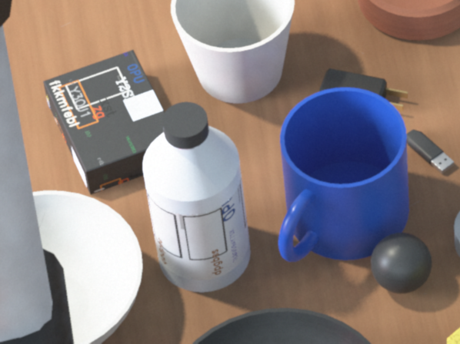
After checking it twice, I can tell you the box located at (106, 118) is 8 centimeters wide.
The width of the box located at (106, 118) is 8 centimeters.
